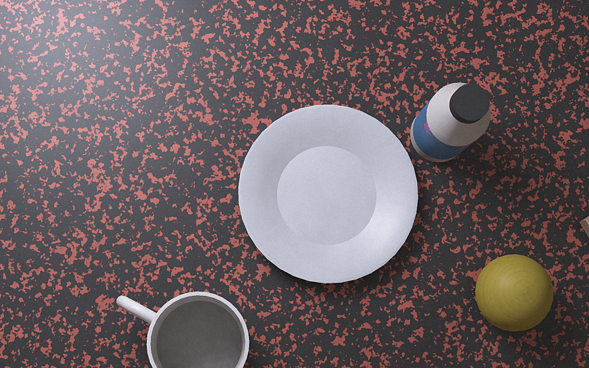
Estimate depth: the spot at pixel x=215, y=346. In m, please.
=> 0.981 m.
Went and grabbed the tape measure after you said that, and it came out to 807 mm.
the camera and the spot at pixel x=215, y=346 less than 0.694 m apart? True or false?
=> False.
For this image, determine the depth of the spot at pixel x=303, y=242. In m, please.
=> 0.822 m.
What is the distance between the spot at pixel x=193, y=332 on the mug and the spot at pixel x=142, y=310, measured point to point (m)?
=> 0.075 m.
